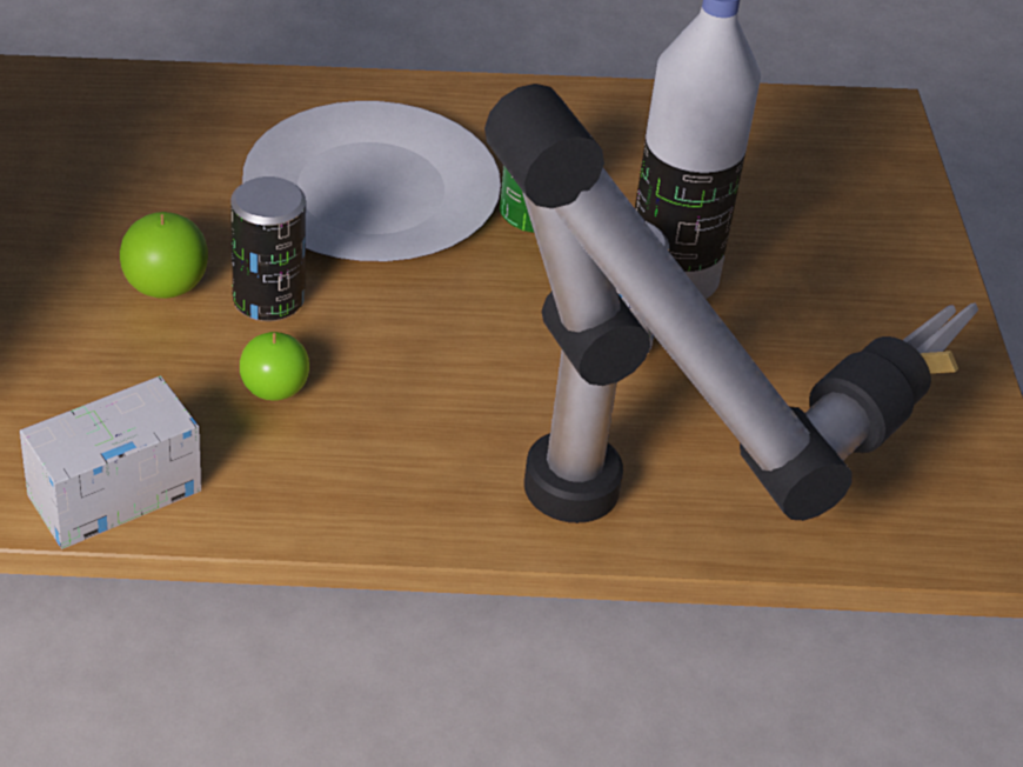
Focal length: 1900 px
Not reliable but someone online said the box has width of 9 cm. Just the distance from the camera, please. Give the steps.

Physical size ≈ 9.9 cm
Edges: (89, 404), (136, 517)
Apparent size = √((136 − 89)² + (517 − 404)²) = 122 px
Distance from the camera = focal length × physical size ÷ apparent size = 1900 × 9.9 ÷ 122 = 154.2 cm
